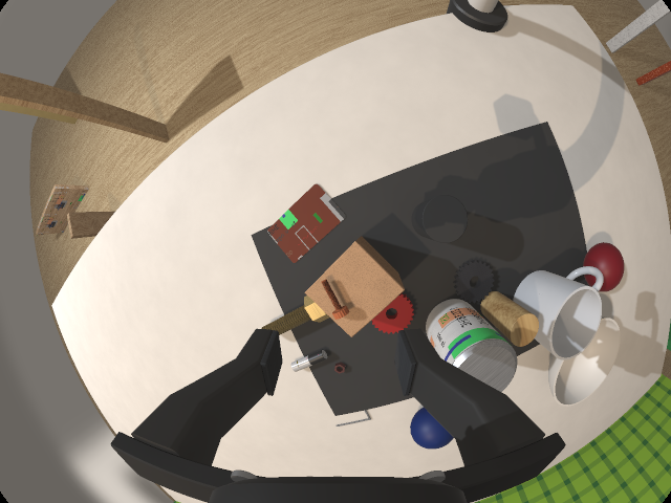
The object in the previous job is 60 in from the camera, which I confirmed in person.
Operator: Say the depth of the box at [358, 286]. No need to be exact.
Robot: 9 in
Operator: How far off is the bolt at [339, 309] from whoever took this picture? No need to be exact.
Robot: 9 in
